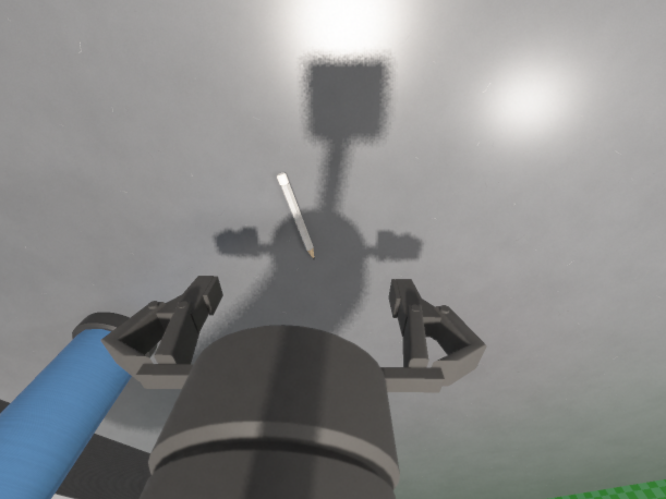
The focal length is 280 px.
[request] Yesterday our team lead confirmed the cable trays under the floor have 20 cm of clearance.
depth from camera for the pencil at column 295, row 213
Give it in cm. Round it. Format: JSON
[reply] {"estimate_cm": 24}
